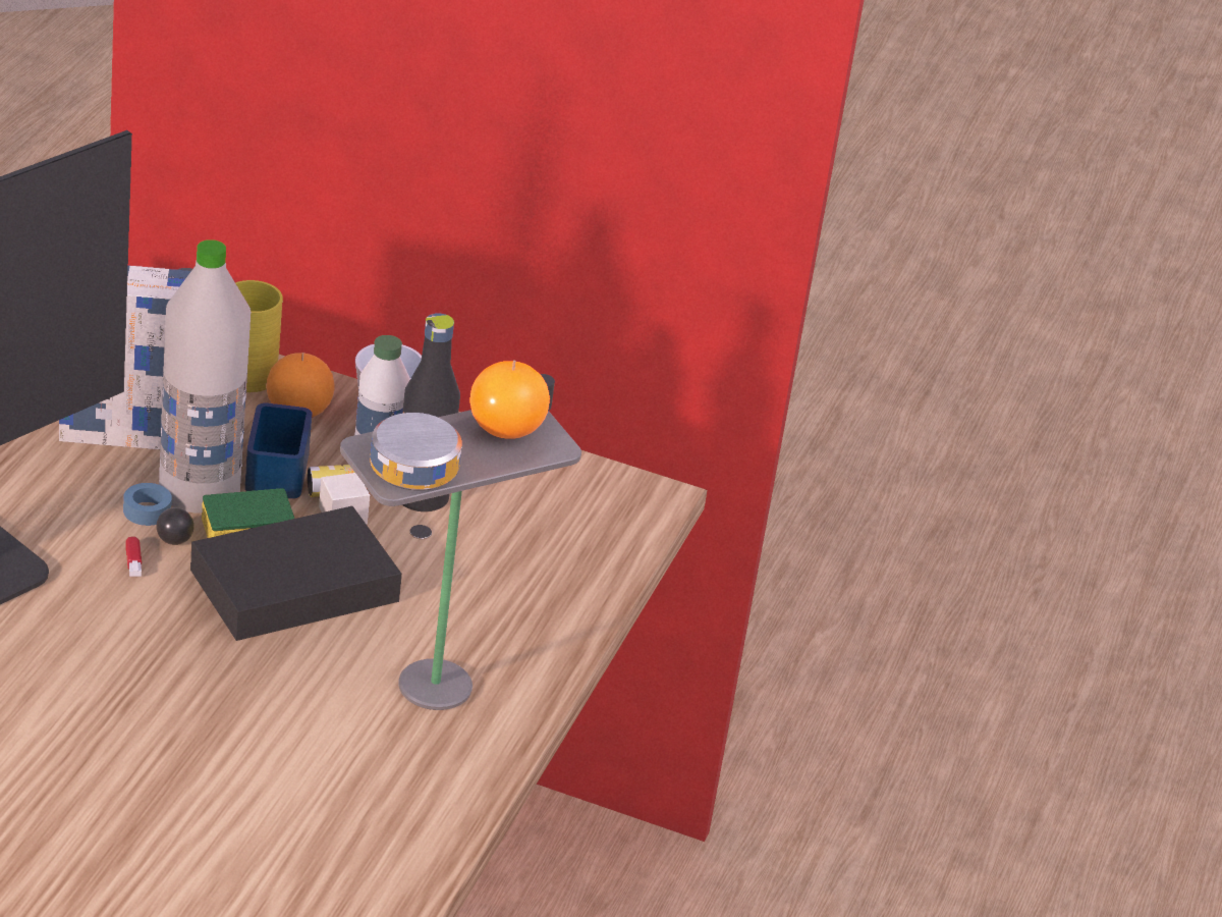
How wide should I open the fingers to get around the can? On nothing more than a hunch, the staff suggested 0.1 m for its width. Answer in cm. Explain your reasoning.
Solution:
Depth: about 290.1 cm
Opposite edges: (371, 447), (460, 455)
Apparent size = sqrt((460 - 371)^2 + (455 - 447)^2) = 89 px
Focal length: about 3090 px
Physical size = depth * apparent size / focal length = 290.1 * 89 / 3090 = 8.4 cm
